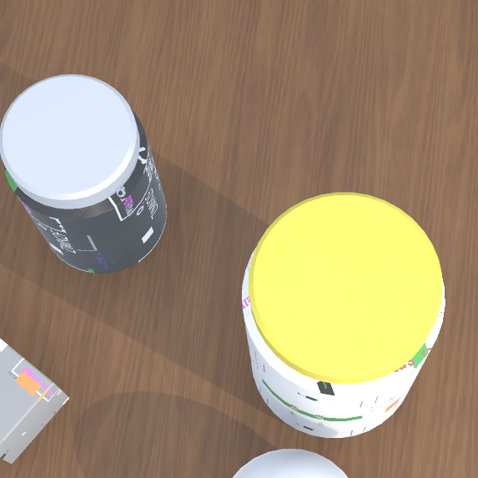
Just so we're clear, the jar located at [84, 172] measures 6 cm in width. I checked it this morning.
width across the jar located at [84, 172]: 6 cm
